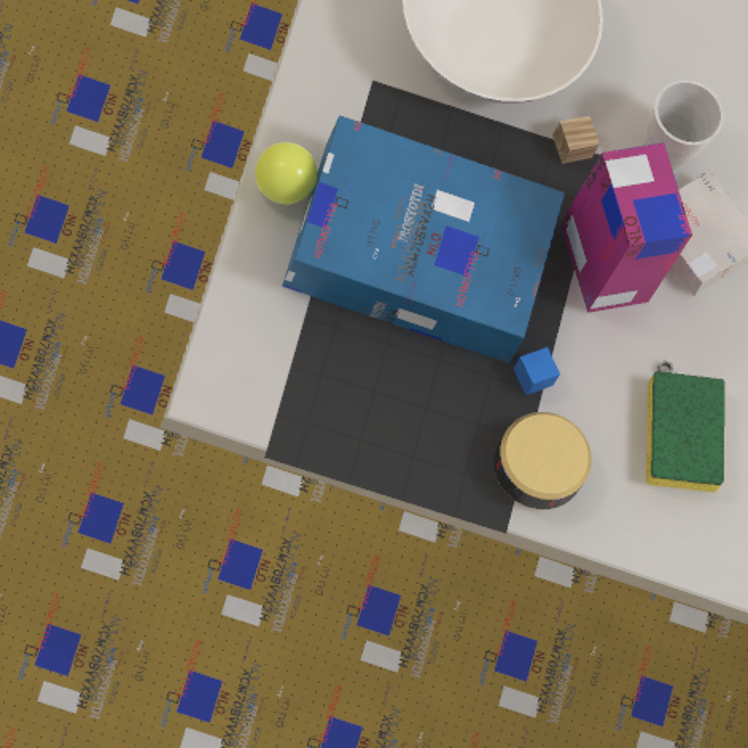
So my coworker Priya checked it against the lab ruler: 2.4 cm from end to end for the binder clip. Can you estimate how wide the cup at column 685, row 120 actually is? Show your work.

Distance from the camera ≈ 414.5 cm
Edge pixels: (656, 100), (708, 143)
Apparent size = √((708 - 656)² + (143 - 100)²) = 67 px
Focal length ≈ 4400 px
Real size = distance from the camera × apparent size / focal length = 414.5 × 67 / 4400 = 6.3 cm
